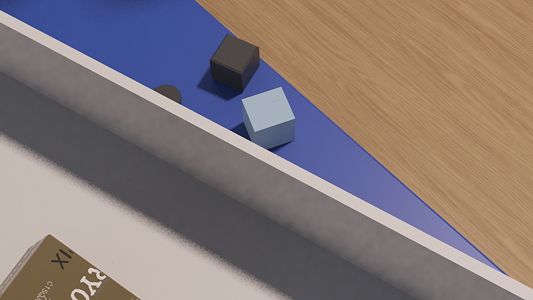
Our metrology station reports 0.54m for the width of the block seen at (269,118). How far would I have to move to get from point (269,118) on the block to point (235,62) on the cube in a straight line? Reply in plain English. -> Close to 0.048m.
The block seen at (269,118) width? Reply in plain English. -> It looks closer to 0.03m, so I'd double-check that 0.54m.
